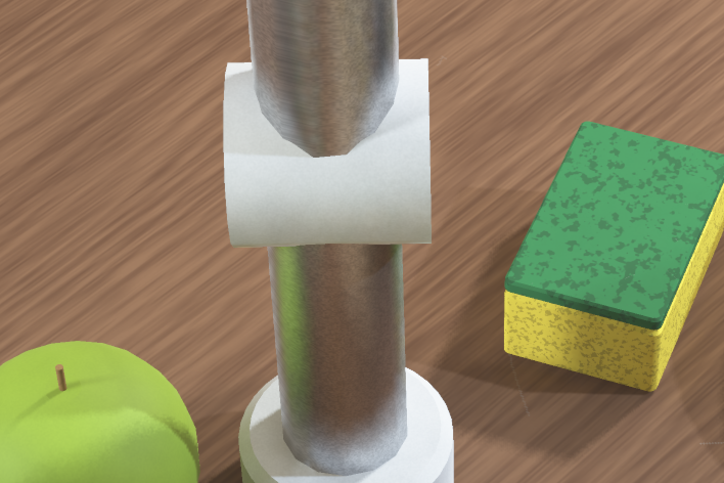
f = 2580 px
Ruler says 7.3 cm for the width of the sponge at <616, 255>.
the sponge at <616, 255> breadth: 7.3 cm
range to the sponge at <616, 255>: 103.3 cm
